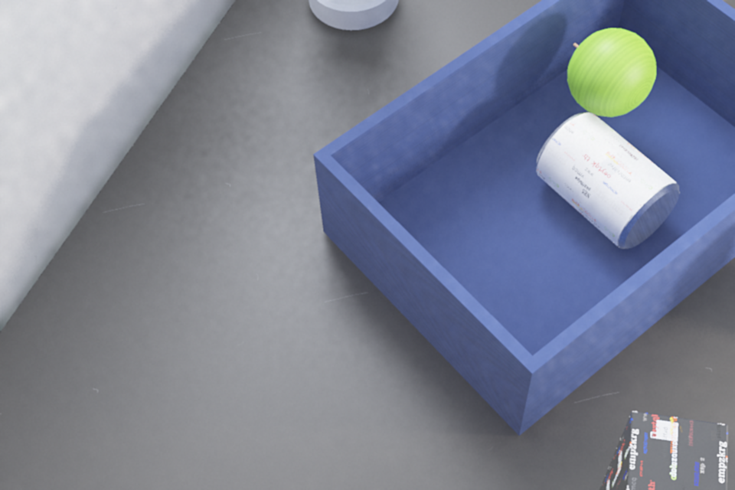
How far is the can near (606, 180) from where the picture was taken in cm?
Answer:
96.4 cm
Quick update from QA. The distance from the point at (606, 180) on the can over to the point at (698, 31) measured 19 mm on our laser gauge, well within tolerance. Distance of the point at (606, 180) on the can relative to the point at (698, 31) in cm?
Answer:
I think there's been a mix-up: it looks like 18.7 cm, not 19 mm.
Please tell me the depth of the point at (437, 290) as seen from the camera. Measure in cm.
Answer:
87.9 cm
